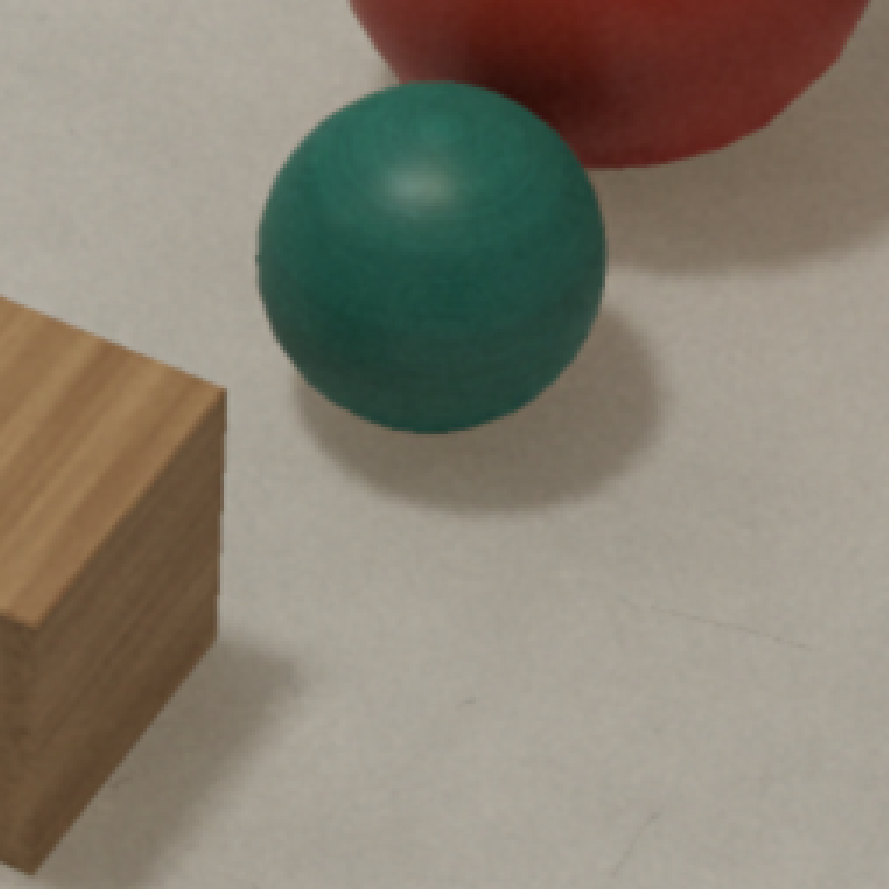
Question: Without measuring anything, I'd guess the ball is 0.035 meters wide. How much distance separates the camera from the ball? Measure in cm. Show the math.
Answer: True span ≈ 4.2 cm
Opposite edges: (308, 381), (555, 134)
Apparent span = sqrt((555 - 308)^2 + (381 - 134)^2) = 349 px
Focal length ≈ 7070 px
Depth = focal length * true span / apparent span = 7070 * 4.2 / 349 = 85.1 cm
